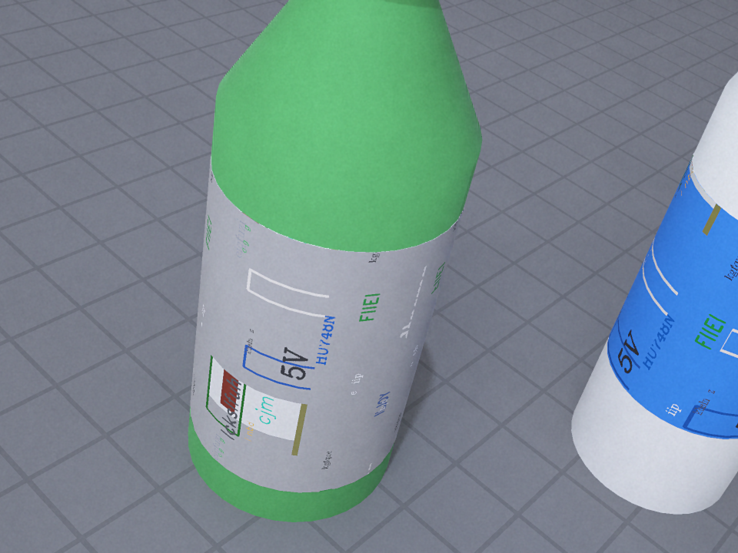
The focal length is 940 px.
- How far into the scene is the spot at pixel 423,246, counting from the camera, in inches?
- 9.1 inches.
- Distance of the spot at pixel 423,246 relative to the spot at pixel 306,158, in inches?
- 1.5 inches.
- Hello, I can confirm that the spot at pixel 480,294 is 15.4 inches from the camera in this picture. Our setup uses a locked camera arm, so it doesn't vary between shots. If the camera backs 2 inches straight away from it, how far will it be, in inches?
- 17.4 inches.
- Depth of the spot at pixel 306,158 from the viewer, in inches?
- 8.3 inches.
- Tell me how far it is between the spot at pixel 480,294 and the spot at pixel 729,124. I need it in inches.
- 6.2 inches.
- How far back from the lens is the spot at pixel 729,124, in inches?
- 9.8 inches.
